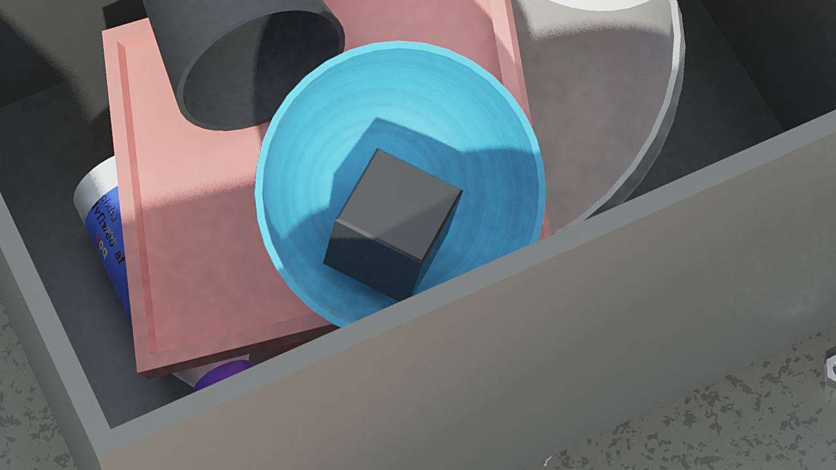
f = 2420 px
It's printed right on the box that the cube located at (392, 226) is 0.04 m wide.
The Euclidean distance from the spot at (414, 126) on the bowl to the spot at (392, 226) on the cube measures 0.07 m.
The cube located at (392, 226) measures 0.04 m across.
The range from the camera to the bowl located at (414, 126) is 0.96 m.
